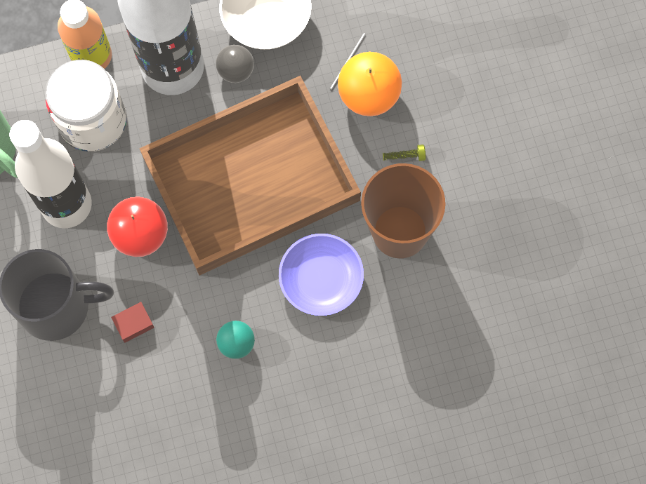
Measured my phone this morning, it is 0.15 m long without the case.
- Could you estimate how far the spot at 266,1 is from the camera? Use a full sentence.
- The range from the camera to the spot at 266,1 is 1.78 m.
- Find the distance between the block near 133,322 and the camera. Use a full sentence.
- The range from the camera to the block near 133,322 is 1.66 m.
